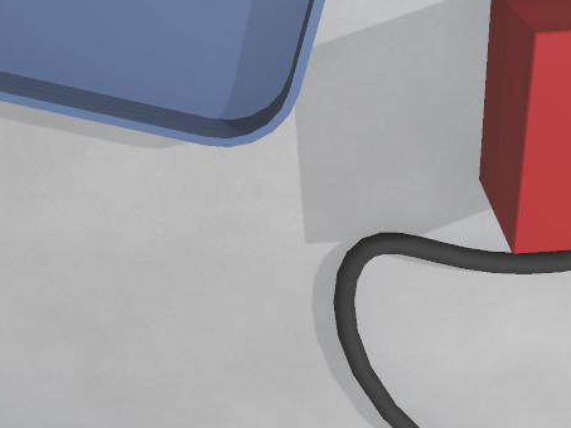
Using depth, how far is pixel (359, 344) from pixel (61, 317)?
roughly 8.9 cm
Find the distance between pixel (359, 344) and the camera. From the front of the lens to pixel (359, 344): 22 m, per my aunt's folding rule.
I think there's been a mix-up: it looks like 22 cm, not 22 m.
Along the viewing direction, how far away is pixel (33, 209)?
roughly 20 cm
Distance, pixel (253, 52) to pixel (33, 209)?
roughly 7.6 cm
